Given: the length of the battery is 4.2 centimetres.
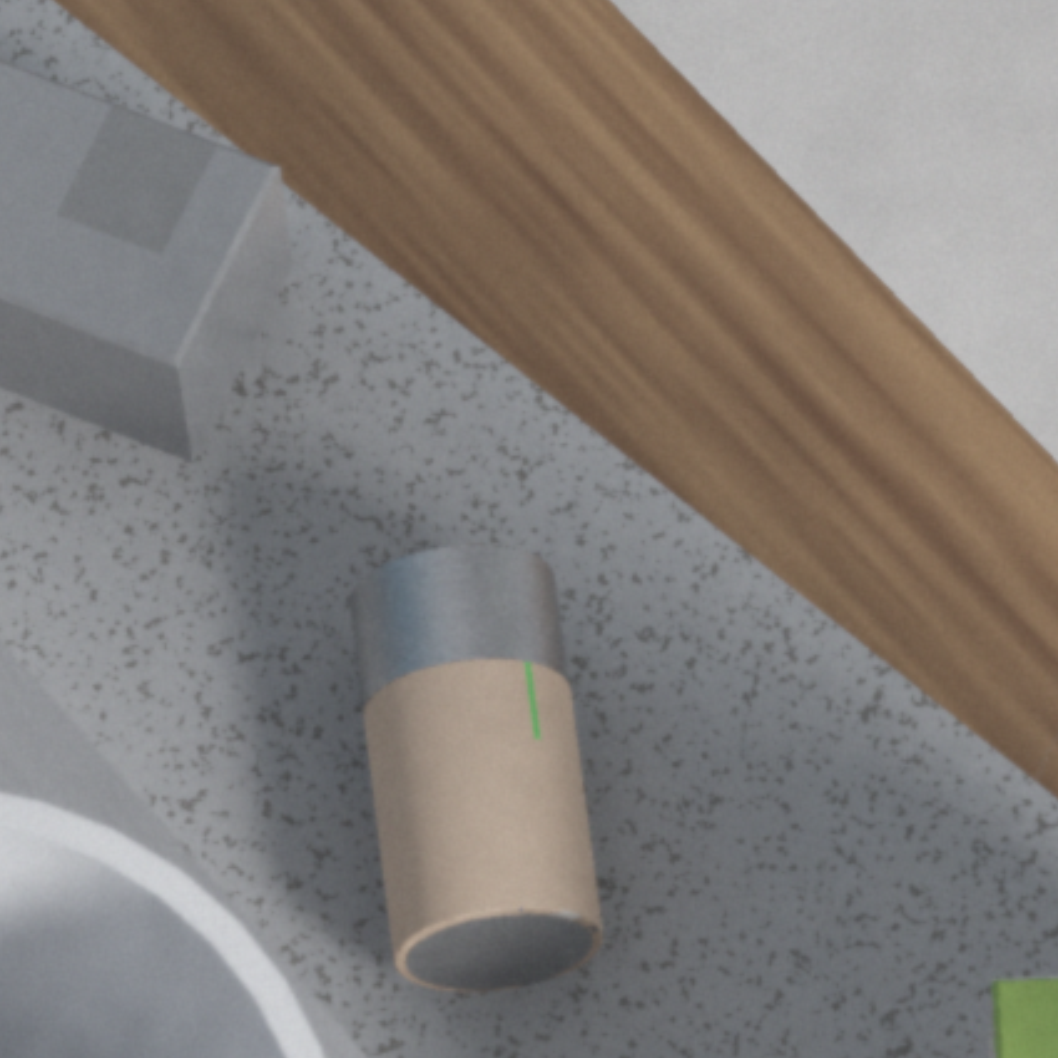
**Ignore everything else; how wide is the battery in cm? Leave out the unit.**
2

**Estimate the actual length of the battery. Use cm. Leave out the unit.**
4.2

